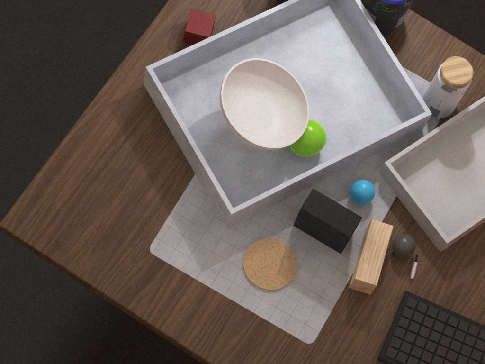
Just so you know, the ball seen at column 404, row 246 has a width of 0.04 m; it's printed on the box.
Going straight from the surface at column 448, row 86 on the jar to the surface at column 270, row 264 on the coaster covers 0.45 m.
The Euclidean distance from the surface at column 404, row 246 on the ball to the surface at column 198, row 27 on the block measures 0.55 m.
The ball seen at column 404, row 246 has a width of 0.04 m.
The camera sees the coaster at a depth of 2.68 m.
